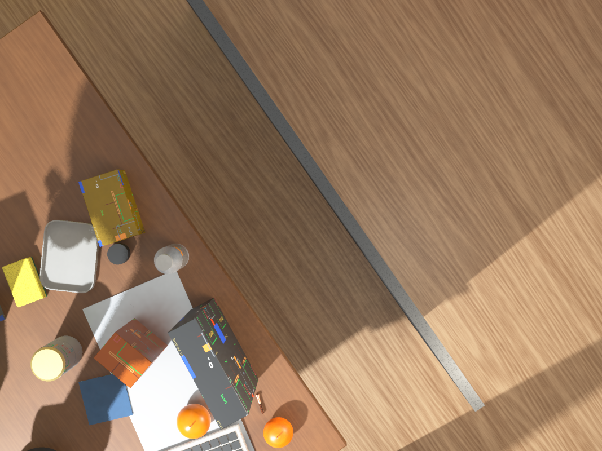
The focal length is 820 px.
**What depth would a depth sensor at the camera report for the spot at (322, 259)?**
7.6 ft

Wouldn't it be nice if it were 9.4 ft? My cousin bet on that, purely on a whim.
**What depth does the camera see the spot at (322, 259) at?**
7.6 ft

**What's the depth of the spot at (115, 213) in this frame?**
5.2 ft

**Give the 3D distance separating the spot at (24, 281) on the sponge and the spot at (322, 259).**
3 ft

